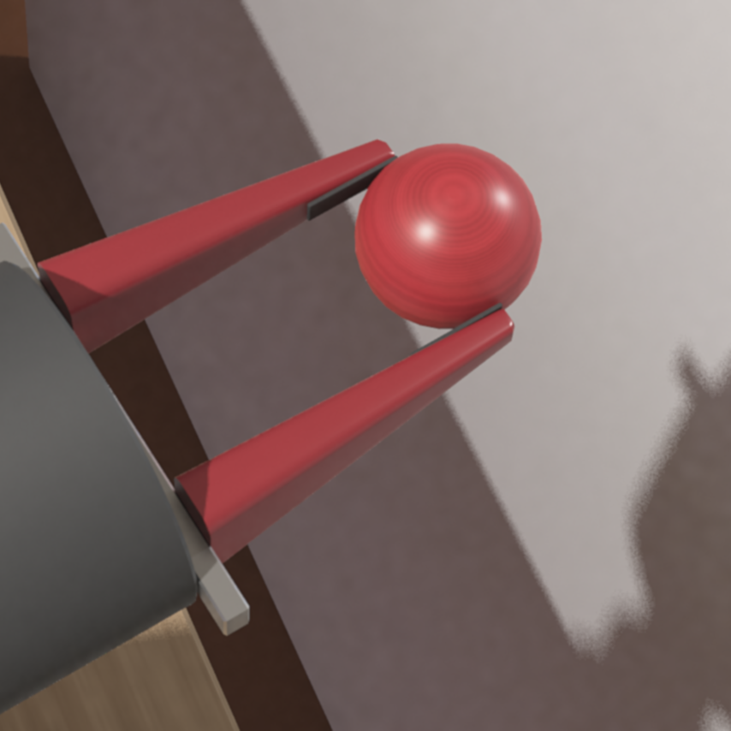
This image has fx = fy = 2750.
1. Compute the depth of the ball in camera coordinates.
0.569 m.
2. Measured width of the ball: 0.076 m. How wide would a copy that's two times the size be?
0.152 m.
